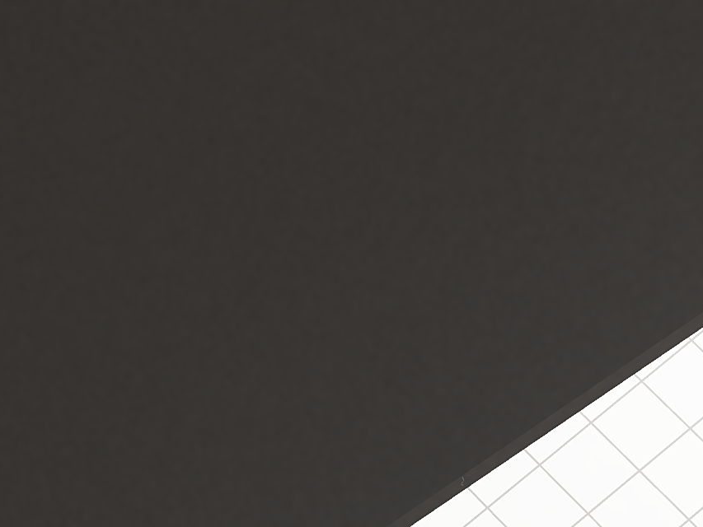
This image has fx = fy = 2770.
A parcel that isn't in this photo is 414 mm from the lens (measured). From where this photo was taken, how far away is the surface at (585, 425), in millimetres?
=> 803 mm
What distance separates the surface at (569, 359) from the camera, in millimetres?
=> 635 mm
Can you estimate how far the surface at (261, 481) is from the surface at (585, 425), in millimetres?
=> 245 mm
